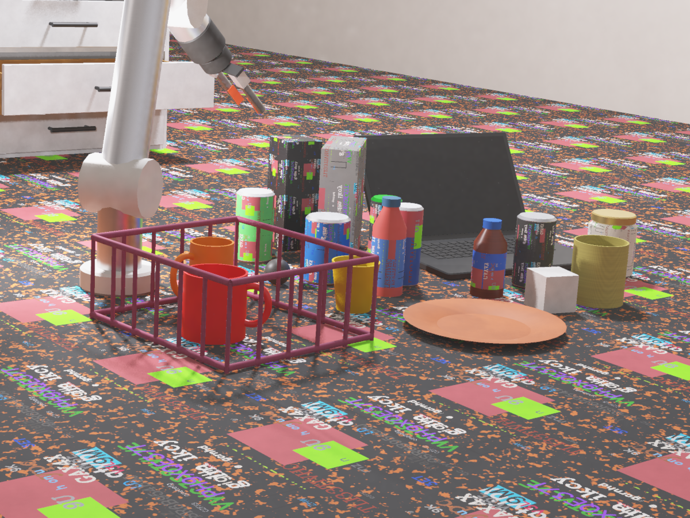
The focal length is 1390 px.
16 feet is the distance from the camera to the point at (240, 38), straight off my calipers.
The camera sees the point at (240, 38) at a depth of 16 feet.
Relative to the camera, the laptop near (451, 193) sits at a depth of 6.3 feet.
